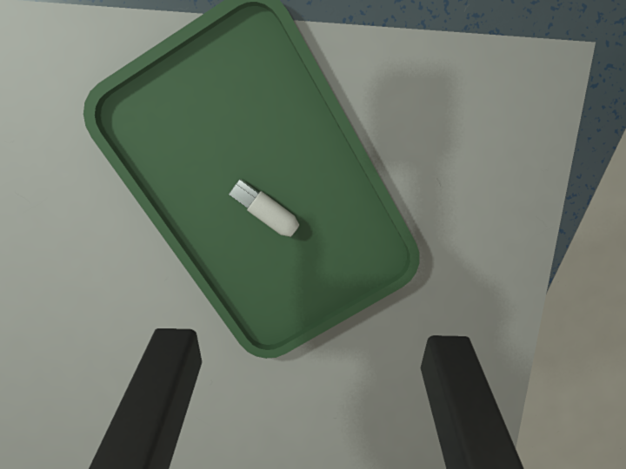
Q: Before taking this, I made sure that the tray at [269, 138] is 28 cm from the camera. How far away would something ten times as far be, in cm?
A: 280
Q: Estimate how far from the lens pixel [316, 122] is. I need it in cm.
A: 27.9
